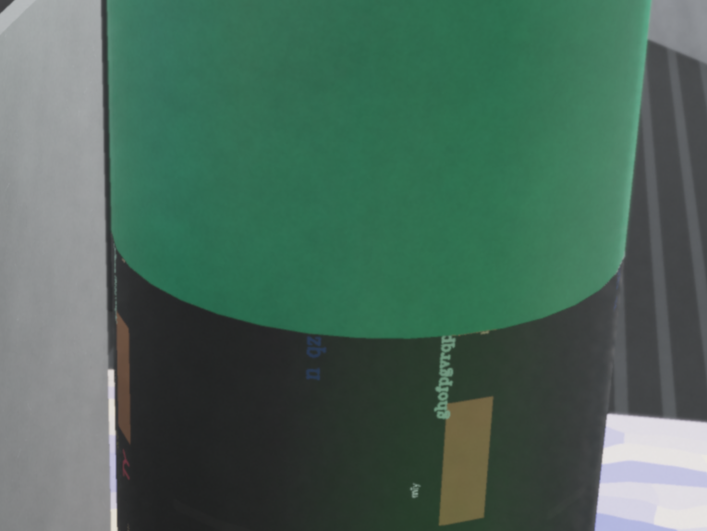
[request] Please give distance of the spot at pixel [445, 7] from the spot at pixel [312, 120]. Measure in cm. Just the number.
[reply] 2.5
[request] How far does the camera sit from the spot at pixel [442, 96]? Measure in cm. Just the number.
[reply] 26.7
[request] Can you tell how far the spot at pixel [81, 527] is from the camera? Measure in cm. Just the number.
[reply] 46.8
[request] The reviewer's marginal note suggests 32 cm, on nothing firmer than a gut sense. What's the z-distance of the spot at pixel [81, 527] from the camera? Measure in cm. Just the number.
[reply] 46.8
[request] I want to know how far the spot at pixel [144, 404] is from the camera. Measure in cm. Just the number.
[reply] 30.8
